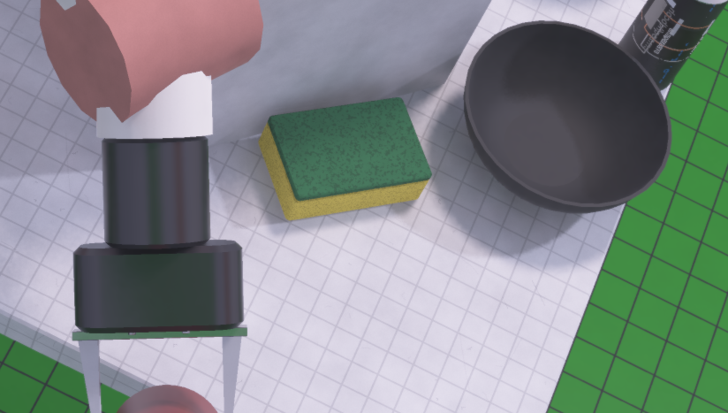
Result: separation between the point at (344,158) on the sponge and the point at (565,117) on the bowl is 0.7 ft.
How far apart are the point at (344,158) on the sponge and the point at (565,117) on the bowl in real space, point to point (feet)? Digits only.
0.7
